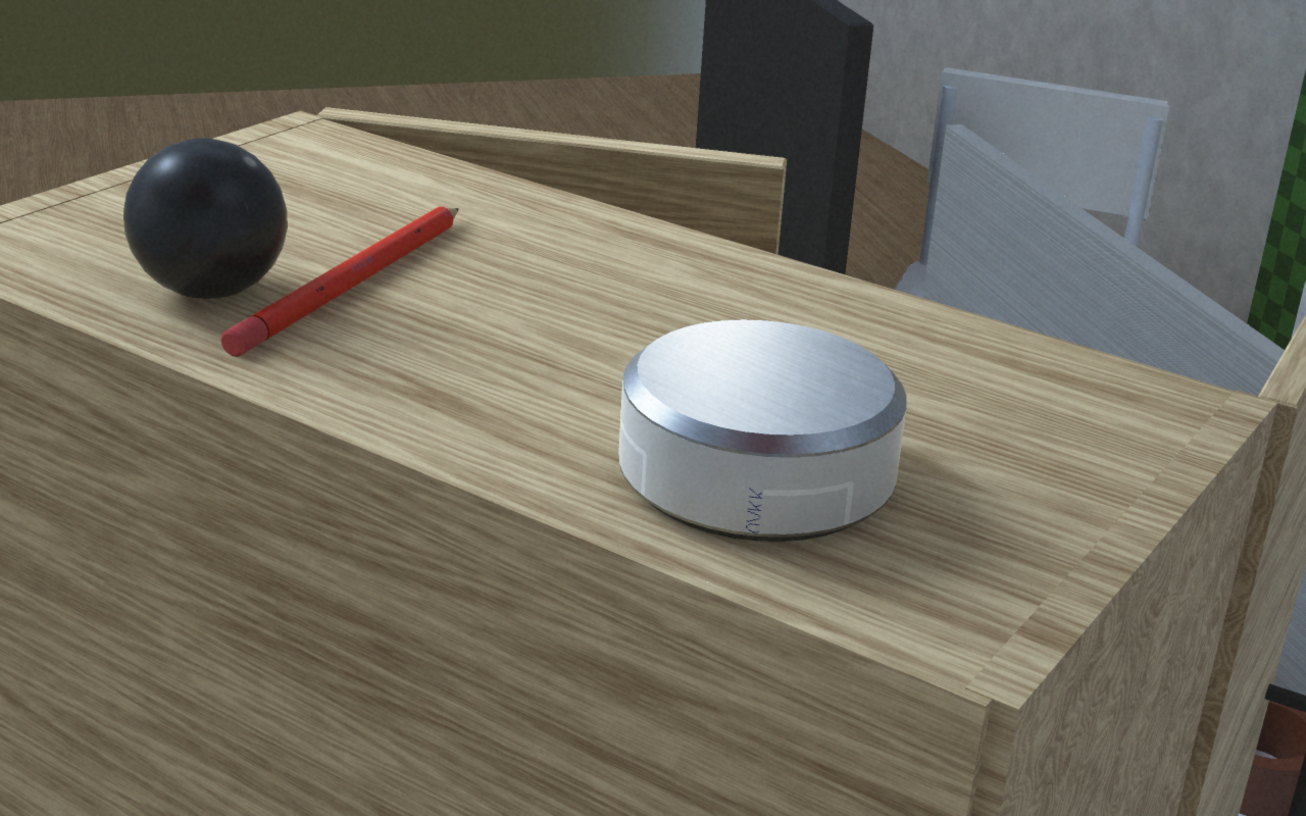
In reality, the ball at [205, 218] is 5.5 centimetres wide.
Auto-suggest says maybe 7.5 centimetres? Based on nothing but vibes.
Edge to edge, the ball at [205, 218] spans 5.5 centimetres.
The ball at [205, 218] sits 59.9 centimetres from the camera.
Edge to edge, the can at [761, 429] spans 8.2 centimetres.
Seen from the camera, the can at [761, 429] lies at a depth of 49.2 centimetres.
